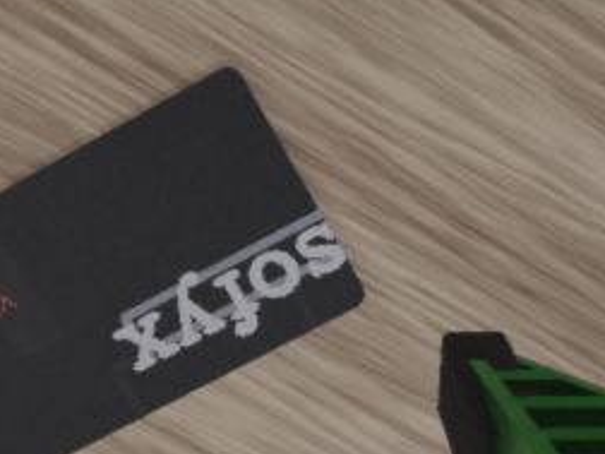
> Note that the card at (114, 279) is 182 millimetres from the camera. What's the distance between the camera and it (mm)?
182 millimetres
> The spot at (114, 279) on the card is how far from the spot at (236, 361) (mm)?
29 millimetres
